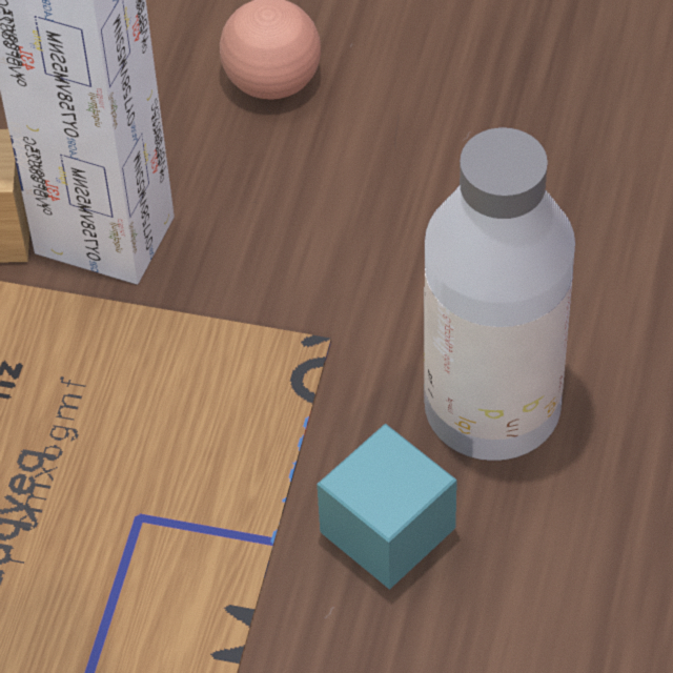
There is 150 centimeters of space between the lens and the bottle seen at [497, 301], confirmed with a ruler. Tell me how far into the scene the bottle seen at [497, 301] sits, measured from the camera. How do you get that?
Distance = 150.0 cm (given)
There's nothing to calculate: the depth is 150.0 cm.
